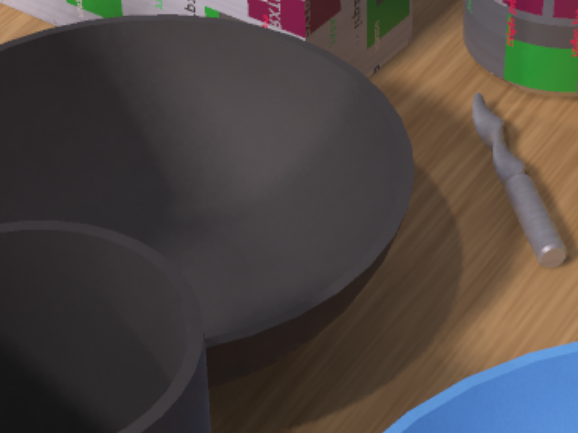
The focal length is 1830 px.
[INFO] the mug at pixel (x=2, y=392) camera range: 16 in
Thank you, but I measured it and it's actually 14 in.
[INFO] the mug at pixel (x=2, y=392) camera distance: 14 in
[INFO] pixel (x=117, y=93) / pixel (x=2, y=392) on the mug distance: 5 in
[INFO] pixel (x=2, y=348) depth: 14 in
